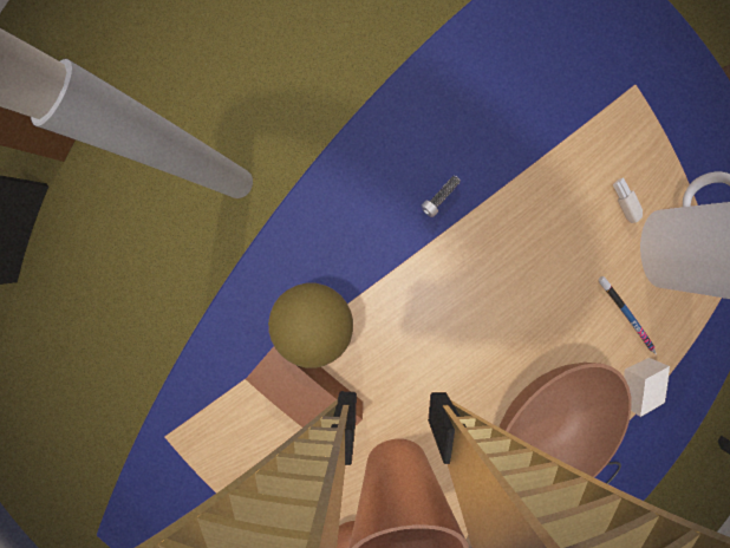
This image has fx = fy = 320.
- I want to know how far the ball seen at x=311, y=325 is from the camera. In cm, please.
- approx. 18.3 cm
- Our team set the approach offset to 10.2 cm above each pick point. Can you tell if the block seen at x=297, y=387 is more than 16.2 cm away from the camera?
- yes
